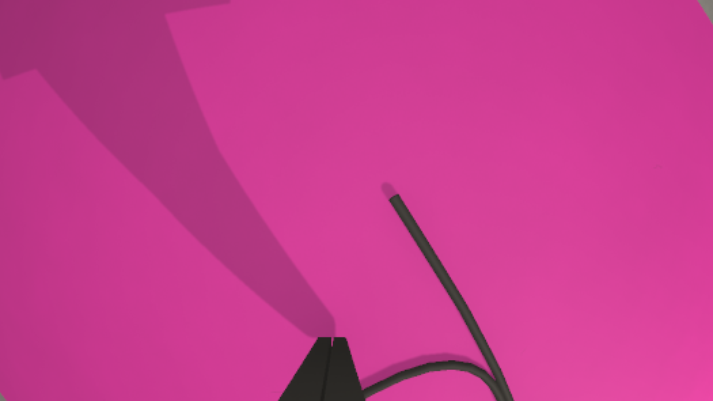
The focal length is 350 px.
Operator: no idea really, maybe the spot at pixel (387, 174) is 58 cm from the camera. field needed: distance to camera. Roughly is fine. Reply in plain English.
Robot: The depth of the spot at pixel (387, 174) is 11 cm.
